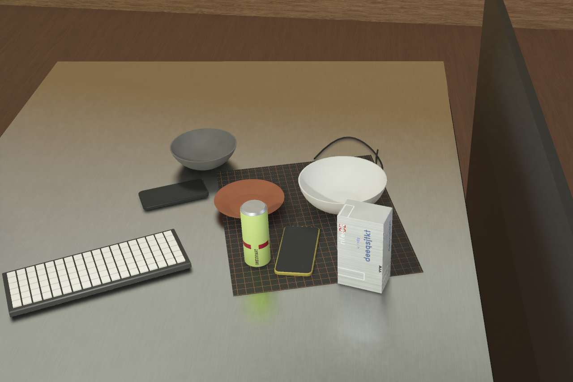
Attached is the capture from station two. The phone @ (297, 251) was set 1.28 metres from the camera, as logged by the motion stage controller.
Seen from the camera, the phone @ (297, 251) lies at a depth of 1.28 metres.
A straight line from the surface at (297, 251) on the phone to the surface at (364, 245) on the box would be 0.15 metres long.
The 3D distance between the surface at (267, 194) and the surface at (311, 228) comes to 0.13 metres.
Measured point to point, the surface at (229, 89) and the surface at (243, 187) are 0.4 metres apart.
